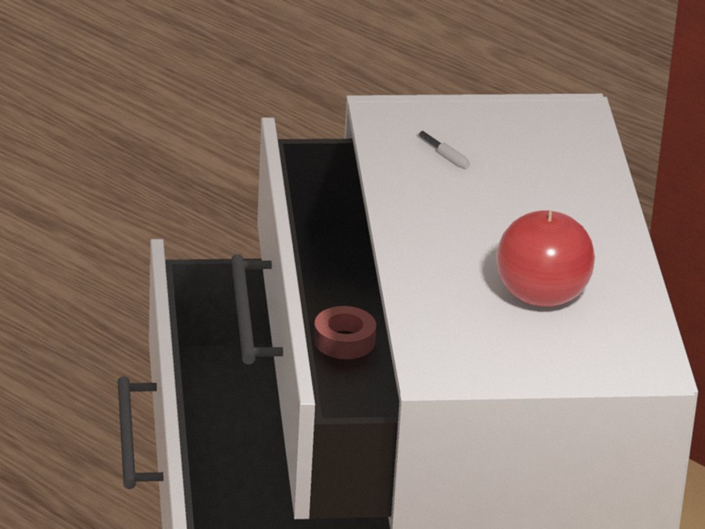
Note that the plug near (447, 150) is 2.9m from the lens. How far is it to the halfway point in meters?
1.45m.
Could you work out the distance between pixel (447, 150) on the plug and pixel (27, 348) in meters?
1.87m.
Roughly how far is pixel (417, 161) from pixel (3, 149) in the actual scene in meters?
2.31m.
